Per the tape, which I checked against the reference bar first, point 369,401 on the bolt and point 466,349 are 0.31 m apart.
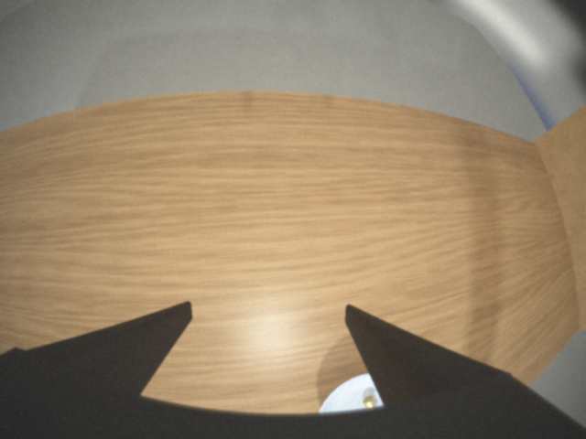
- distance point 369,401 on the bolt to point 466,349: 0.31 m
